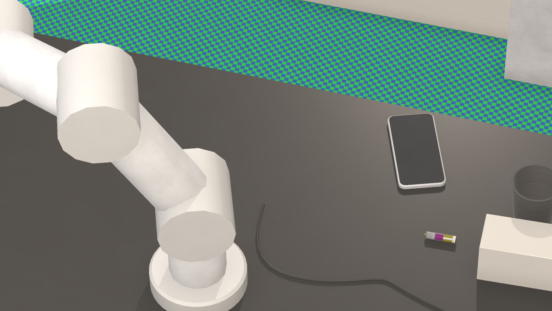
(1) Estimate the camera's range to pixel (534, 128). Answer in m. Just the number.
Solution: 4.4
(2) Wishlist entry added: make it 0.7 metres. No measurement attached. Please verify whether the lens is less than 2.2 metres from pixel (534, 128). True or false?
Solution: false
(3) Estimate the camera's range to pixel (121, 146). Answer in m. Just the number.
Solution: 2.7
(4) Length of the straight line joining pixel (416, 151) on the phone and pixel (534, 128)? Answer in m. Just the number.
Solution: 1.3
